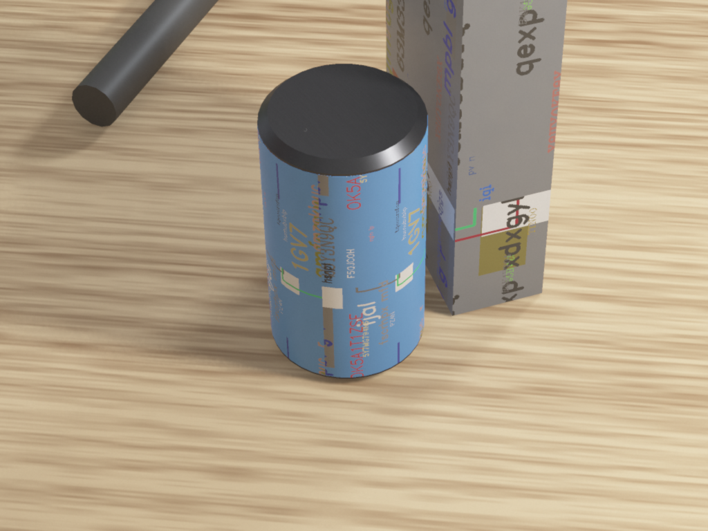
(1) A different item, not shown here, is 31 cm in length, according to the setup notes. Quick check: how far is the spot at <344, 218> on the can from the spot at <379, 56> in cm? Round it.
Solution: It comes to 24 cm.
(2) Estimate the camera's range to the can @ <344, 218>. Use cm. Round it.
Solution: The can @ <344, 218> sits about 67 cm away.
